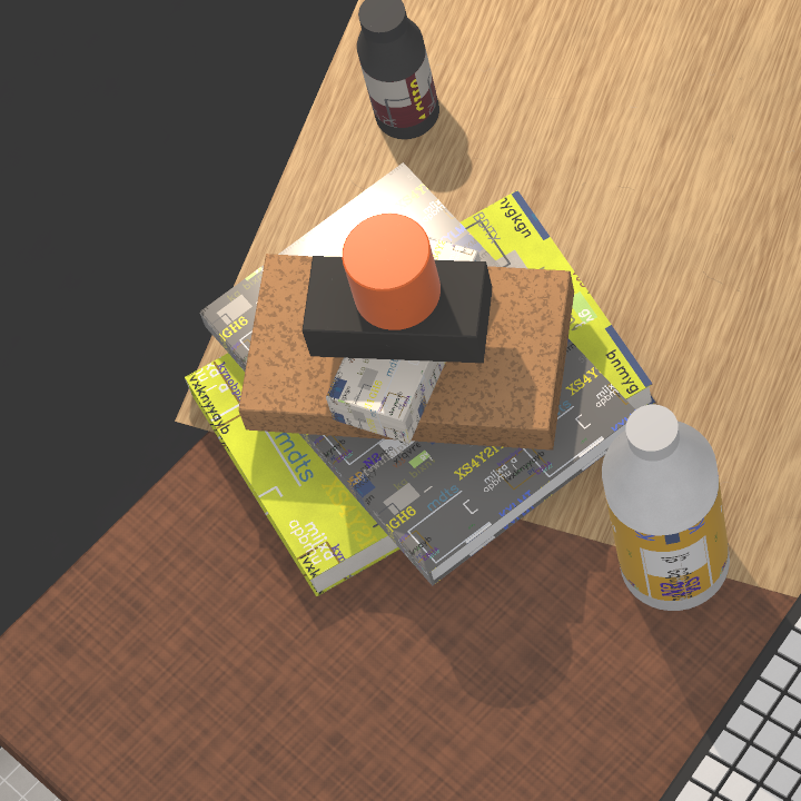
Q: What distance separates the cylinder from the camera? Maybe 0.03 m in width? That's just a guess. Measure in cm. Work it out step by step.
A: Real size ~ 5.1 cm
Edges: (349, 283), (433, 260)
Size in pixels = sqrt((433 - 349)**2 + (283 - 260)**2) = 87 px
Focal length ~ 3750 px
Distance from the camera = focal length * real size / size in pixels = 3750 * 5.1 / 87 = 219.8 cm
